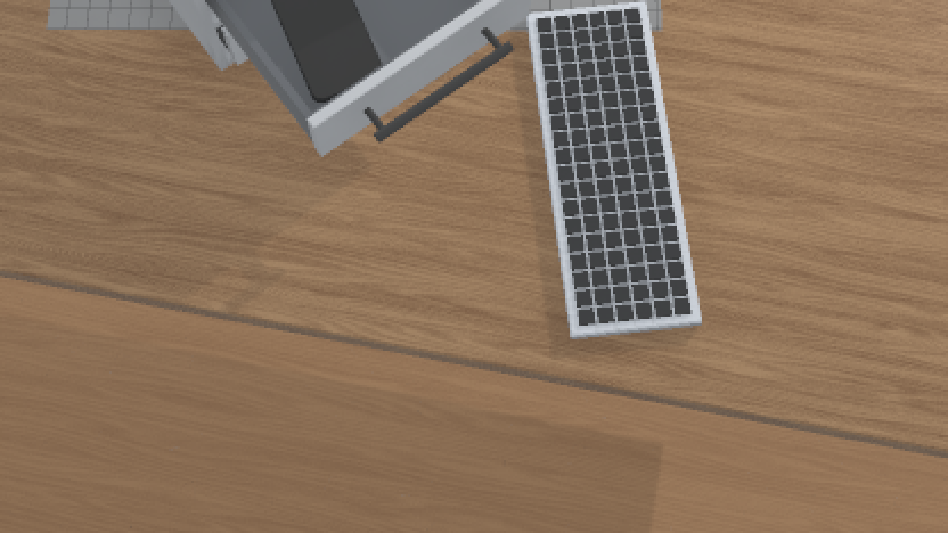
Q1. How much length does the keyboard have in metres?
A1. 0.35

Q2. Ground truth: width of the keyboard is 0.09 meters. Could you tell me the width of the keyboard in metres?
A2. 0.09

